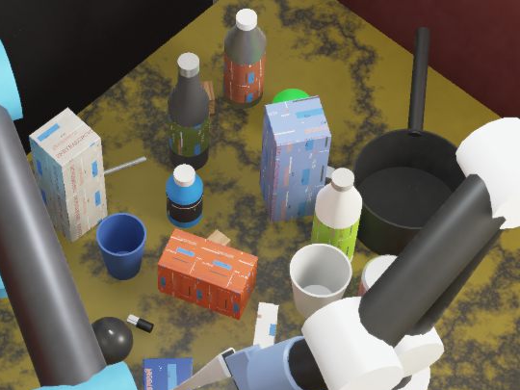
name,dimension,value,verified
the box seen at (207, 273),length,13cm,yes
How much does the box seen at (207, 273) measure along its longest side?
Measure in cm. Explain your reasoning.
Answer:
Real size ≈ 13.0 cm (from the question)
There's nothing to calculate: the length is 13.0 cm.
